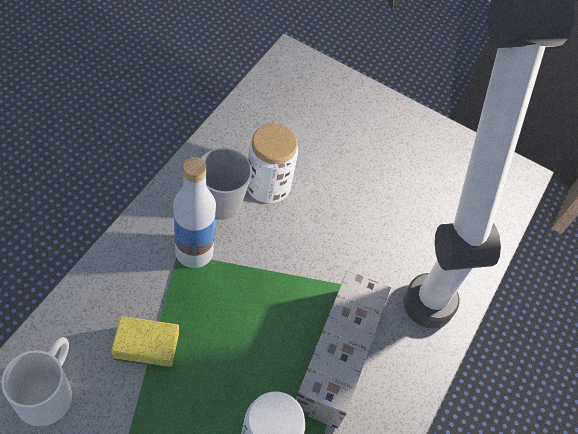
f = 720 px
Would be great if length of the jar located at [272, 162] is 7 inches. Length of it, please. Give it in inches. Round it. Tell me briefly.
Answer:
Around 5 inches, longest side.
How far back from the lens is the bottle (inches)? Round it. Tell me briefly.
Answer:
The depth is 40 inches.
